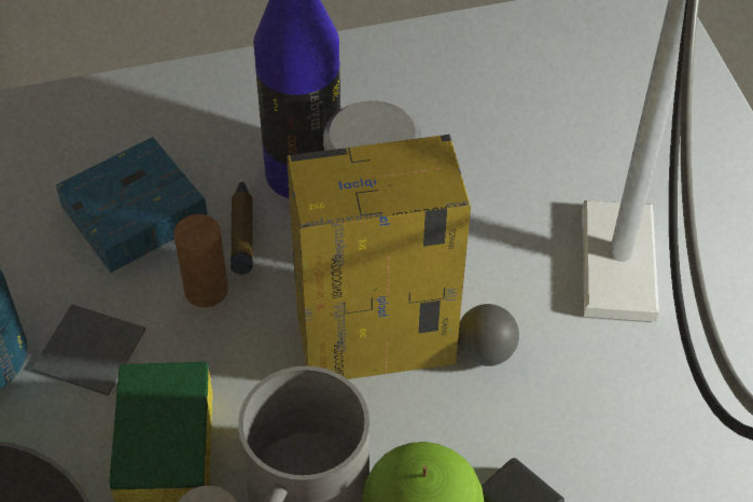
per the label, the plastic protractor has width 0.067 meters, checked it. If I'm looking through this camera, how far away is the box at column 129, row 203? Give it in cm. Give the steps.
Actual size ≈ 8.8 cm
Opposite edges: (79, 230), (184, 175)
Apparent size = √((184 − 79)² + (230 − 175)²) = 119 px
Focal length ≈ 1340 px
Distance from the camera = focal length × actual size / apparent size = 1340 × 8.8 / 119 = 99.1 cm
